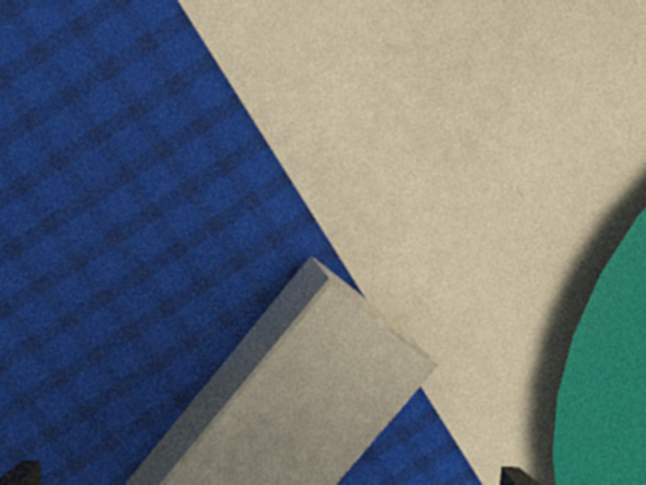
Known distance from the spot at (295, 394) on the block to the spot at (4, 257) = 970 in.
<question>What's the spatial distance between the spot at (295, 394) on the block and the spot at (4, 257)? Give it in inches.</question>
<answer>It looks closer to 4.2 in, so I'd double-check that 970 in.</answer>
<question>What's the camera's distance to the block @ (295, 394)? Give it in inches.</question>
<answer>5.1 in</answer>
